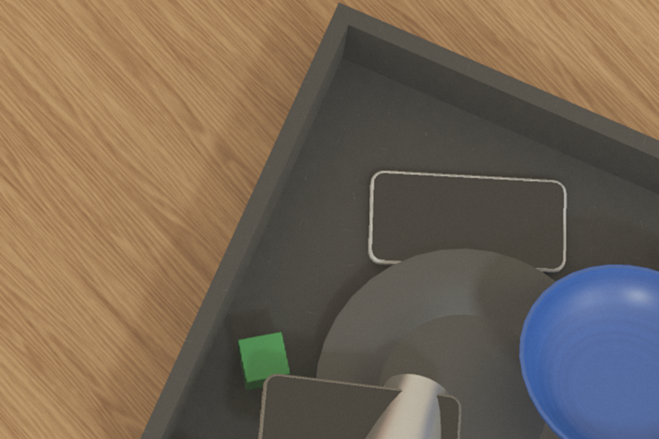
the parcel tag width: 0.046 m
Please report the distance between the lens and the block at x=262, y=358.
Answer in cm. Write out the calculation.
Physical size ≈ 3.5 cm
Endpoints: (241, 365), (286, 356)
Size in pixels = √((286 − 241)² + (365 − 356)²) = 46 px
Focal length ≈ 1880 px
Depth = focal length × physical size ÷ size in pixels = 1880 × 3.5 ÷ 46 = 143.0 cm
